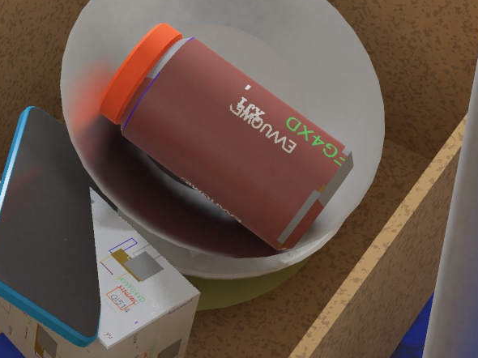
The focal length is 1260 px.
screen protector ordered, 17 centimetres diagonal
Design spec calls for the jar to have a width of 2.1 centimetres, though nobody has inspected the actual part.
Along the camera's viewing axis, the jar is 67.7 centimetres out.
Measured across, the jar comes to 6.7 centimetres.
